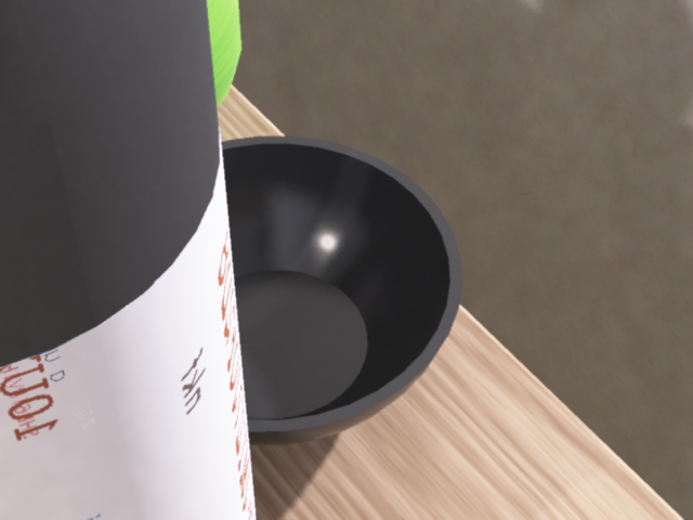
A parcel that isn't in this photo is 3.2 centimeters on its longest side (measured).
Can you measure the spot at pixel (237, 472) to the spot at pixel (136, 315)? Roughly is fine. About 7 centimeters.
